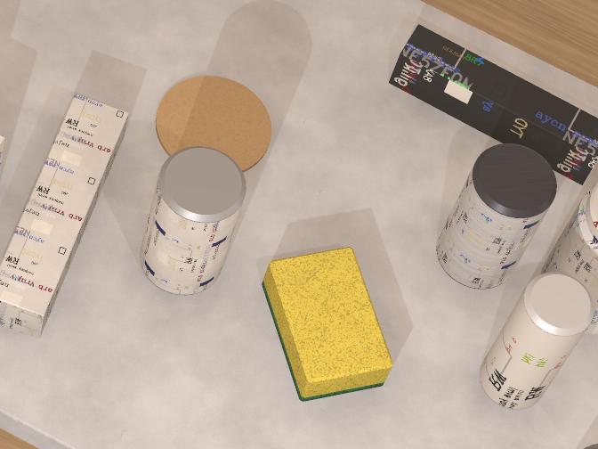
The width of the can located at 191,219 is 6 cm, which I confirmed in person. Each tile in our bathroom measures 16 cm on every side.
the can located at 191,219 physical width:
6 cm
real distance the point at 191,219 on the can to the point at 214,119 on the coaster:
19 cm
